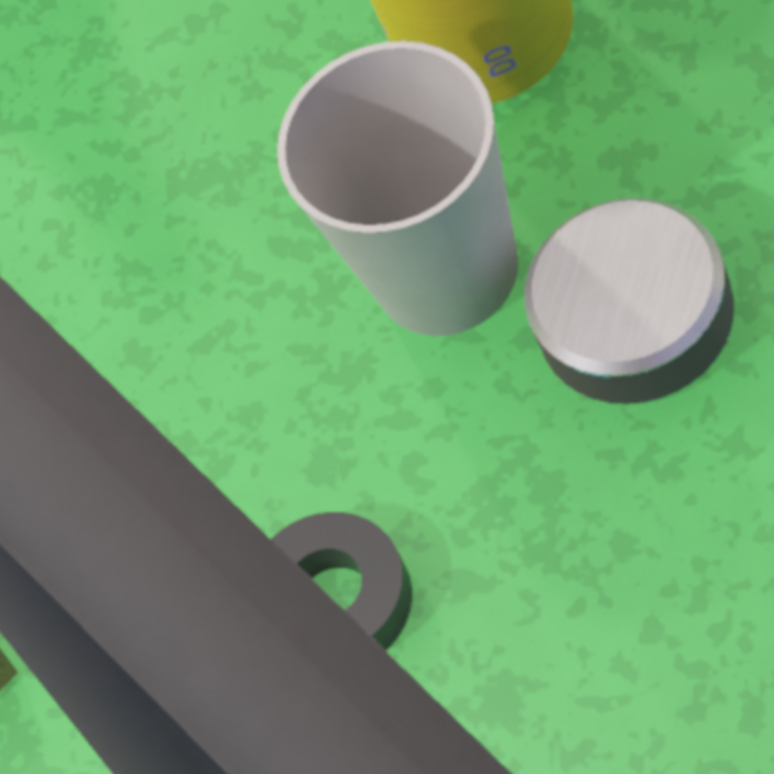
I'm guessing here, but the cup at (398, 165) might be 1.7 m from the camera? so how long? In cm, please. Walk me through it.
Depth ≈ 176.8 cm
Endpoints: (328, 66), (509, 292)
Span in pixels = √((509 - 328)² + (292 - 66)²) = 290 px
Focal length ≈ 4200 px
Actual span = depth × span in pixels / focal length = 176.8 × 290 / 4200 = 12.2 cm
